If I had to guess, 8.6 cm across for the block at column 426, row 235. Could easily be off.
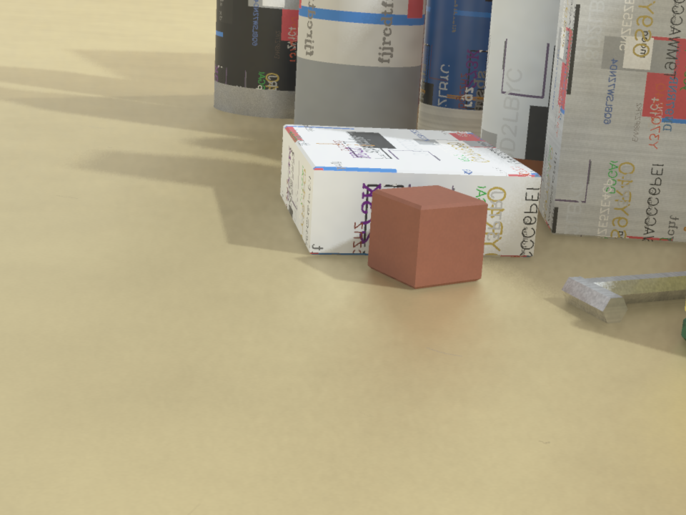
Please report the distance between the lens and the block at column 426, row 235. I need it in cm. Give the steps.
Real size ≈ 3.4 cm
Edges: (369, 233), (484, 240)
Apparent size = √((484 - 369)² + (240 - 233)²) = 115 px
Focal length ≈ 1140 px
Distance = focal length × real size / apparent size = 1140 × 3.4 / 115 = 33.7 cm
